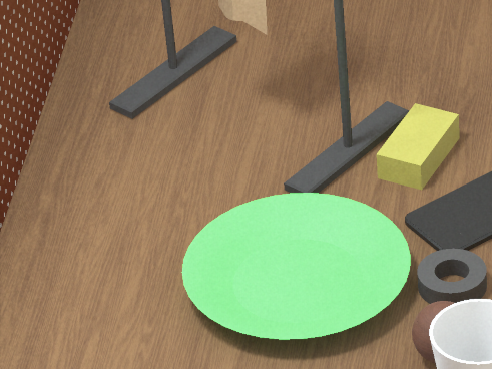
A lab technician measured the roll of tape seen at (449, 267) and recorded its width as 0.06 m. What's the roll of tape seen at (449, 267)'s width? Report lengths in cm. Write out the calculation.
Real size ~ 6.0 cm (your figure)
So the width is 6.0 cm.
